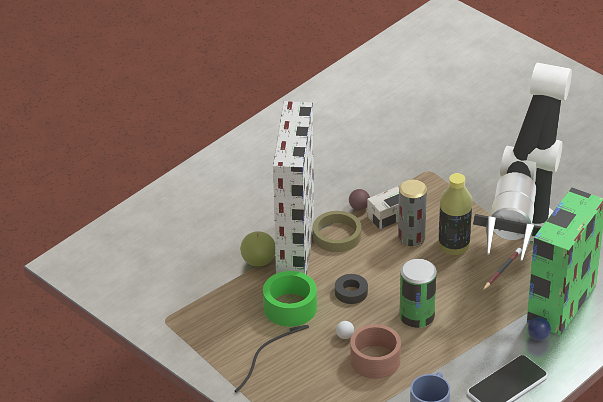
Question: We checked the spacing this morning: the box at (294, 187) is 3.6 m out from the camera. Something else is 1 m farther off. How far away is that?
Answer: 4.6 m.

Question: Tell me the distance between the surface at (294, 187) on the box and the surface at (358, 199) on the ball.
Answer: ~0.32 m.

